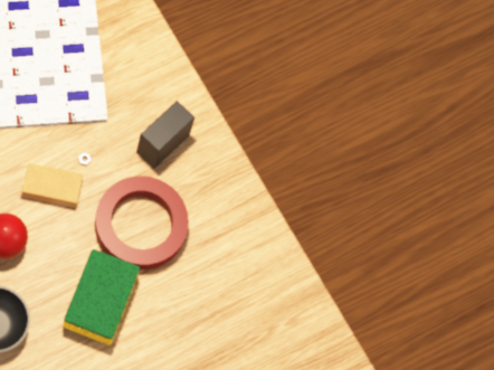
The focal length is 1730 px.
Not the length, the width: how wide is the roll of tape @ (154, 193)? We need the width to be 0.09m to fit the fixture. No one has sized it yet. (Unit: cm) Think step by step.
Depth: about 213.7 cm
Opposite edges: (100, 200), (183, 241)
Apparent size = sqrt((183 - 100)^2 + (241 - 200)^2) = 93 px
Physical size = depth * apparent size / focal length = 213.7 * 93 / 1730 = 11.5 cm
